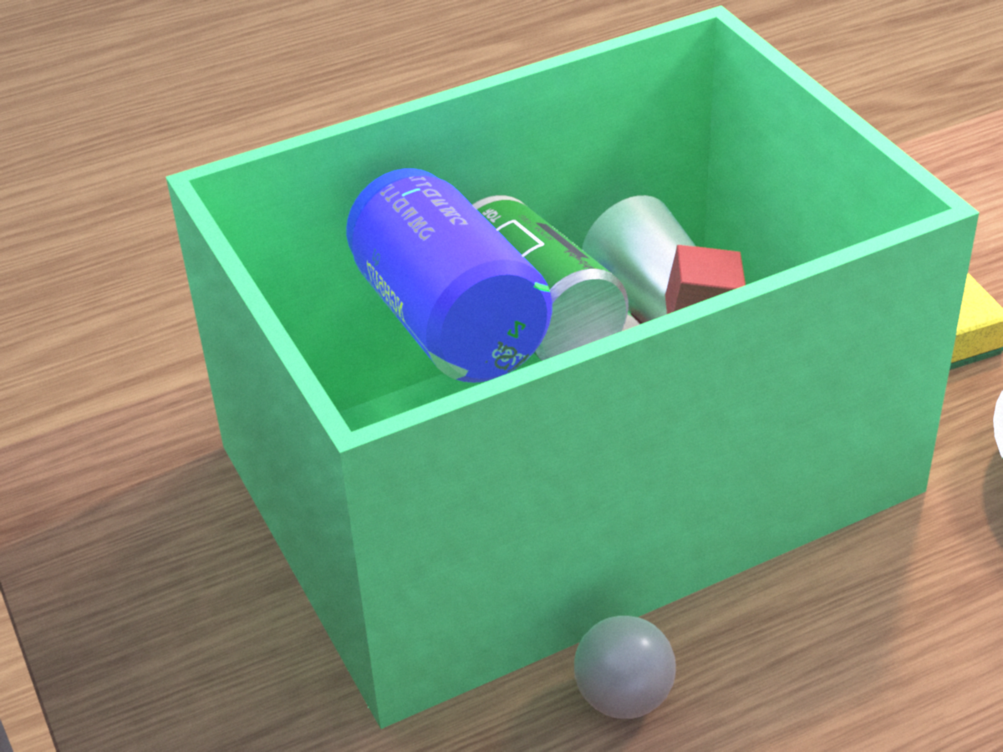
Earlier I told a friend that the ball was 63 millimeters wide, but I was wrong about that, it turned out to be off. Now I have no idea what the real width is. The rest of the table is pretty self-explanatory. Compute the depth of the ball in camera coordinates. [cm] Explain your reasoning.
Actual span ~ 5.5 cm
Edges: (574, 667), (675, 667)
Apparent span = 675 - 574 = 101 px
Focal length ~ 1660 px
Depth = focal length * actual span / apparent span = 1660 * 5.5 / 101 = 90.4 cm
